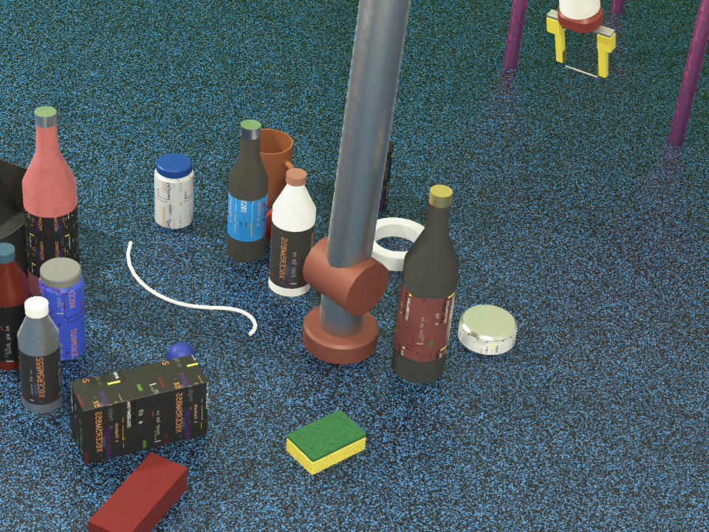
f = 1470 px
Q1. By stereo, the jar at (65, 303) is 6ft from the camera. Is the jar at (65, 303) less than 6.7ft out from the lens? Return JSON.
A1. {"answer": true}

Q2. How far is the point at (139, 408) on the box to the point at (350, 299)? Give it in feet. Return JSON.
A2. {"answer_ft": 1}

